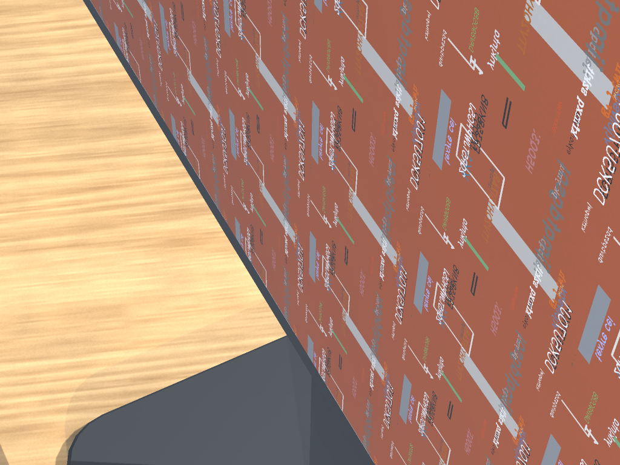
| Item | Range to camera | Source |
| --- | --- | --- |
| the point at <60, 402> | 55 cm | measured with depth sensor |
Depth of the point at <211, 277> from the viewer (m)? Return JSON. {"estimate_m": 0.591}
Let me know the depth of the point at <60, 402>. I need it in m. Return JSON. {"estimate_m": 0.55}
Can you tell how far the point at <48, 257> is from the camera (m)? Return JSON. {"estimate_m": 0.596}
